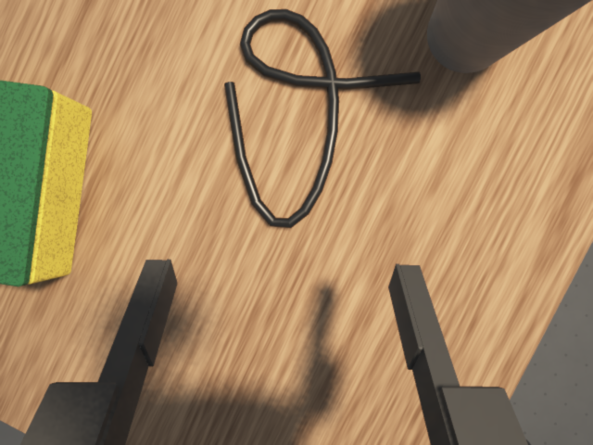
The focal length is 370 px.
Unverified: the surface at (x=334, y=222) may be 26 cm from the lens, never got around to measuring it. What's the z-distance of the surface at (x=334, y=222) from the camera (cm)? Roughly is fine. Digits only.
23

